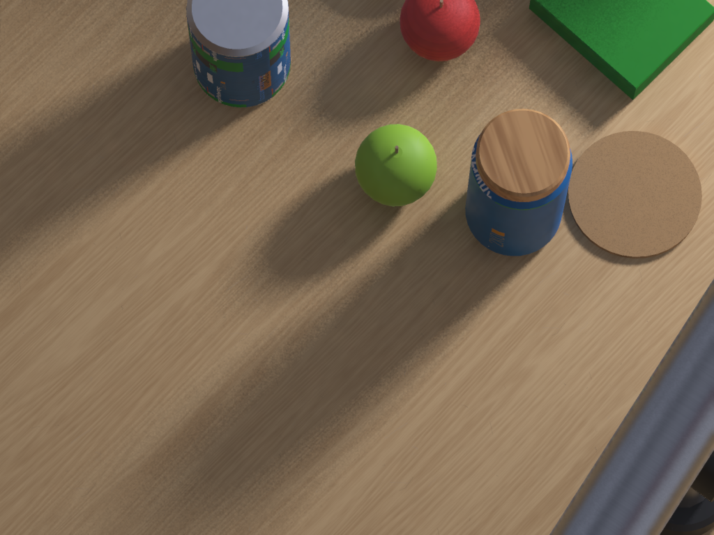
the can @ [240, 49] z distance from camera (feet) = 6.9
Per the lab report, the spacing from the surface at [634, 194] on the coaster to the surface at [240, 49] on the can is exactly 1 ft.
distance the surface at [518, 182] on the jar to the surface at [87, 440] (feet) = 1.2
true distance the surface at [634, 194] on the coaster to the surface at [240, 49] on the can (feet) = 1
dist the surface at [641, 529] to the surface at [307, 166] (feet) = 2.5
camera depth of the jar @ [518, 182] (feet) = 6.4
